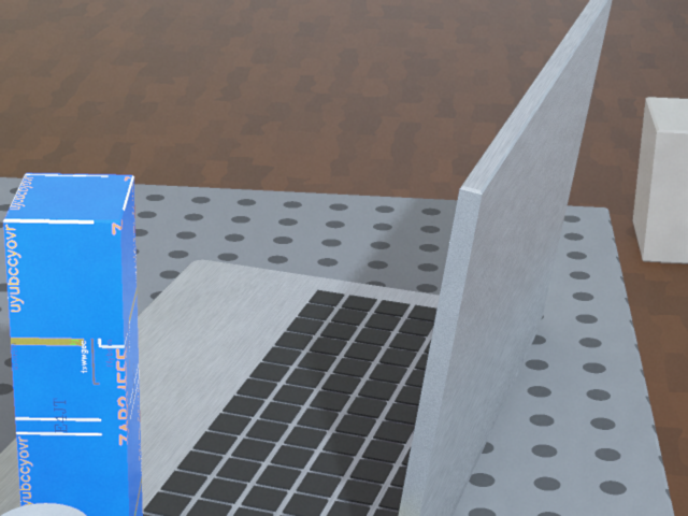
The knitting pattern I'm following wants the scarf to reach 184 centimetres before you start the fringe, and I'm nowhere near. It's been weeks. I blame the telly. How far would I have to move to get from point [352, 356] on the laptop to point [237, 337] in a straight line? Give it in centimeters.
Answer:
Roughly 6.5 cm
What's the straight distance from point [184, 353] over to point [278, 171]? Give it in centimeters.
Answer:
Roughly 264.6 cm
